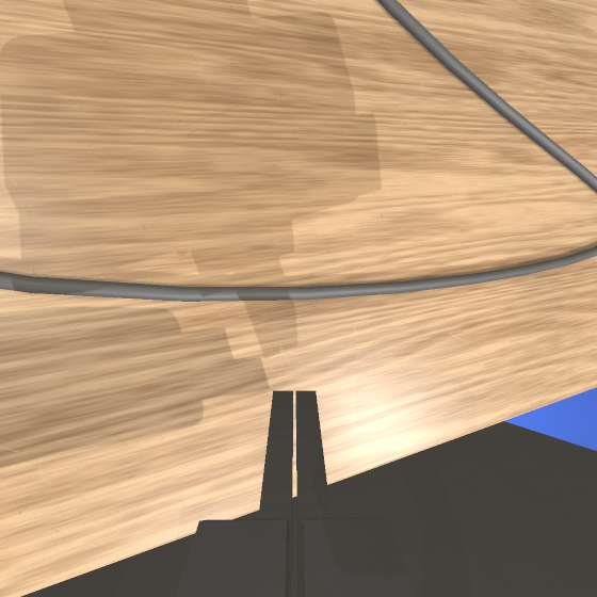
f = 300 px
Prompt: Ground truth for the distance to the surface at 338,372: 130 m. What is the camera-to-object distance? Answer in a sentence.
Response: It looks closer to 127 mm, so I'd double-check that 130 m.

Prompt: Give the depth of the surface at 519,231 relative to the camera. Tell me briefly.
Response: 166 mm from the camera.

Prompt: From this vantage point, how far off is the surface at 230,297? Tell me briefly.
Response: 112 mm from the camera.

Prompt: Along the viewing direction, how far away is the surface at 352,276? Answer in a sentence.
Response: It's roughly 133 mm from the lens.

